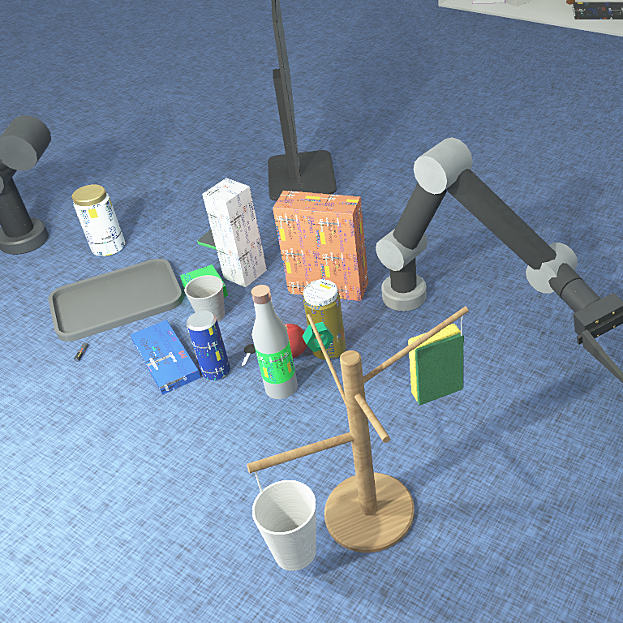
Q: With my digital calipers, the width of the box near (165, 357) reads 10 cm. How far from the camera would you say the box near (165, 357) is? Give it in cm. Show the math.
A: Physical size = 10.0 cm, as given
Edge pixels: (147, 366), (182, 346)
Size in the image = √((182 − 147)² + (366 − 346)²) = 40 px
Focal length ≈ 740 px
Distance = focal length × physical size / size in the image = 740 × 10.0 / 40 = 185.0 cm
